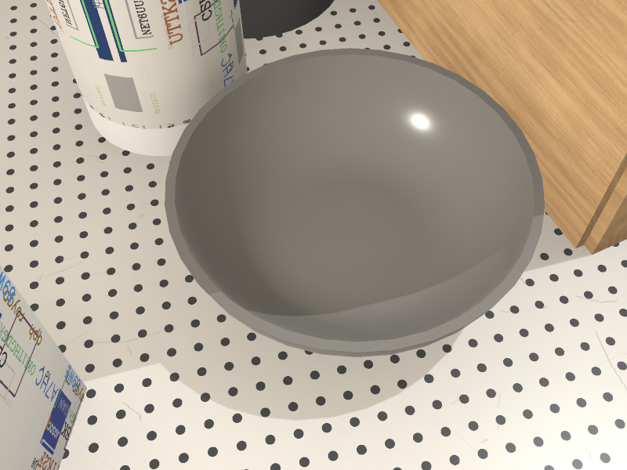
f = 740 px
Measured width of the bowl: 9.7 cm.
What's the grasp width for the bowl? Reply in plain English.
In reality, the bowl is 9.7 cm wide.
